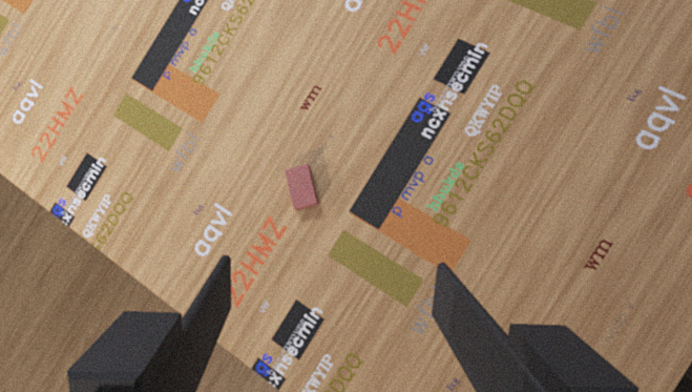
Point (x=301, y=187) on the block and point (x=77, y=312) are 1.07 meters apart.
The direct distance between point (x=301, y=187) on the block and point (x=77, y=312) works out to 1.07 meters.
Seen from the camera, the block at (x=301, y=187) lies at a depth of 0.32 meters.
